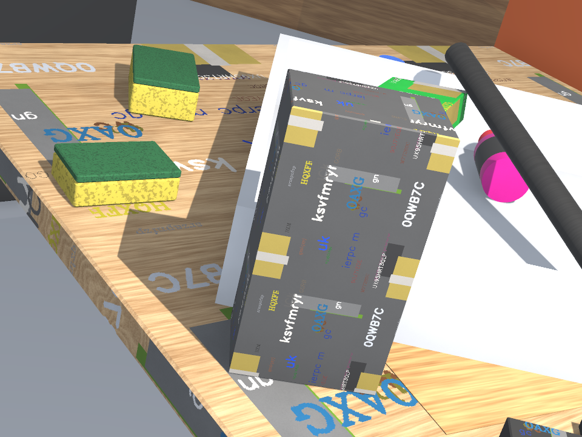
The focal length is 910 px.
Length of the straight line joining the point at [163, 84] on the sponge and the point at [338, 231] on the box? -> 39.5 cm.
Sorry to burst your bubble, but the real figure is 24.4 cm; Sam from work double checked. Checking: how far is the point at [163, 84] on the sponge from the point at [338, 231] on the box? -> 24.4 cm.
